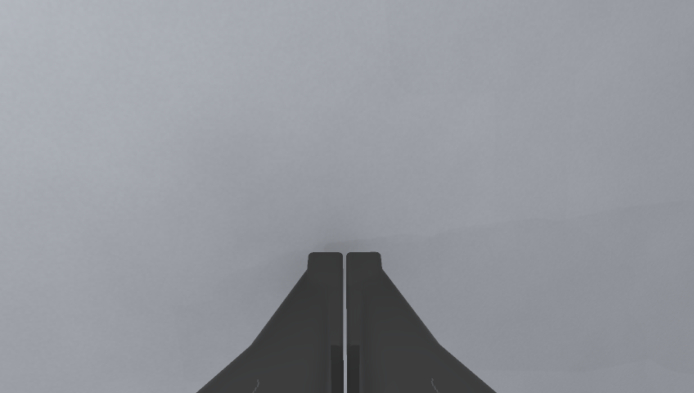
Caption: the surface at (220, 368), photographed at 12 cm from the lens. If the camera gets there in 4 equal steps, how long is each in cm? 3 cm
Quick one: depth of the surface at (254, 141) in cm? around 10 cm
